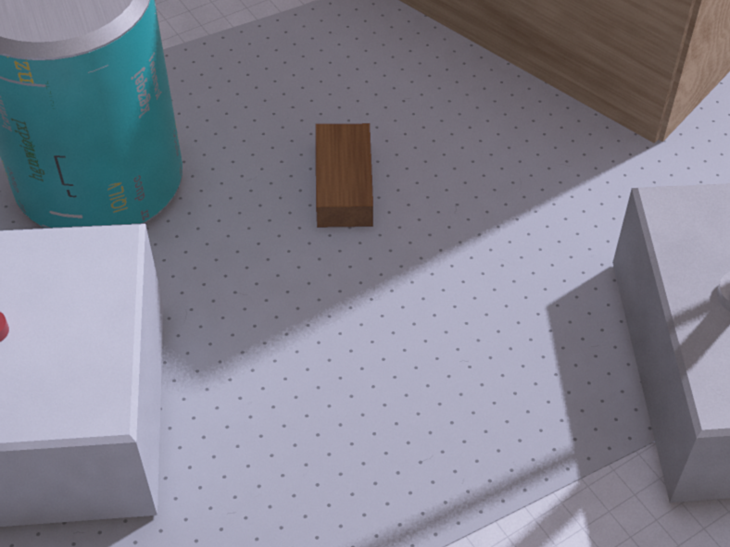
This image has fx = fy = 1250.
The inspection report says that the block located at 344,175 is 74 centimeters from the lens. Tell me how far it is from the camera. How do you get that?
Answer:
Distance = 74.0 cm (your figure)
So the depth is 74.0 cm.
